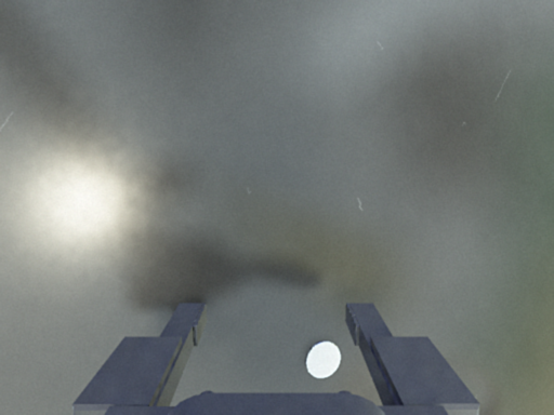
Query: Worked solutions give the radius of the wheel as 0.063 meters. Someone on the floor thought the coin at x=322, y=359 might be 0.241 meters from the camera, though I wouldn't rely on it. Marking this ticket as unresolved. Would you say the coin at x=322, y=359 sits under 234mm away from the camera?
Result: yes
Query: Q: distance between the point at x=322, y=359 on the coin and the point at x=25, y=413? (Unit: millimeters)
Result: 135
